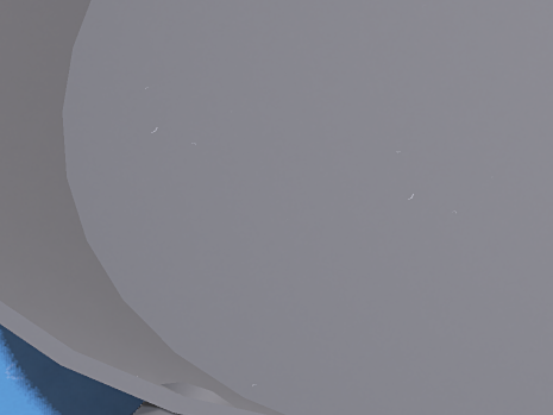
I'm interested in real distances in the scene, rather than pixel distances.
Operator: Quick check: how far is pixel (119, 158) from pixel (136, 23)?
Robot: about 3.4 centimetres
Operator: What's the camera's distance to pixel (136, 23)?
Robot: about 49.1 centimetres
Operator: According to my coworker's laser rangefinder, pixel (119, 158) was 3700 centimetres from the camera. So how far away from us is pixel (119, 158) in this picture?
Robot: It looks closer to 46.9 centimetres, so I'd double-check that 3700 centimetres.
